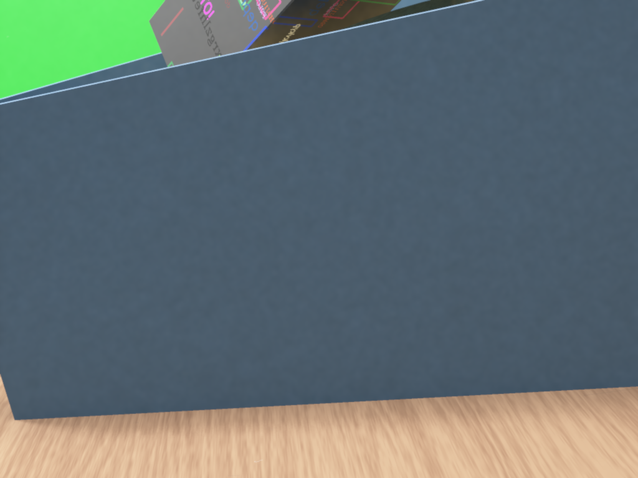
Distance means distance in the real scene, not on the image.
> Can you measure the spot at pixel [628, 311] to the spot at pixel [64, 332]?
28.9 cm
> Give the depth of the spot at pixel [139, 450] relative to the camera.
53.2 cm
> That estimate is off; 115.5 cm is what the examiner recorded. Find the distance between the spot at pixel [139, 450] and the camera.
115.5 cm
